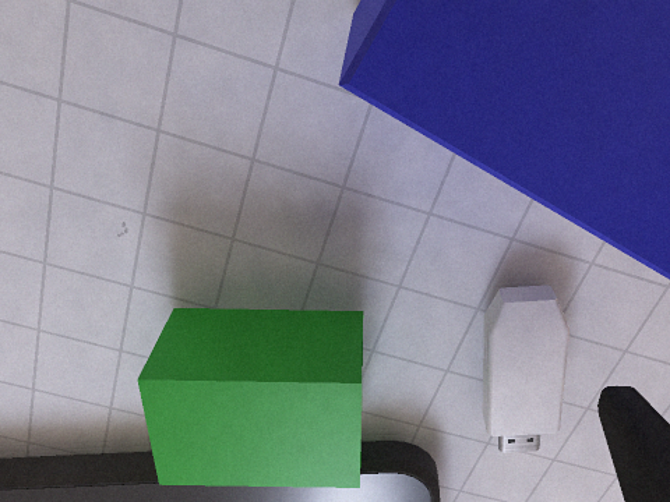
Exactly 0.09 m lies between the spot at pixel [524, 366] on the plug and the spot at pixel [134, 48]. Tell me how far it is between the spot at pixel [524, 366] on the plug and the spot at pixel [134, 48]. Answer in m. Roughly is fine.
0.09 m
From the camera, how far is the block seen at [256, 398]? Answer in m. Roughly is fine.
Approx. 0.11 m
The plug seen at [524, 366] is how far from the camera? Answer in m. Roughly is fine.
Approx. 0.12 m
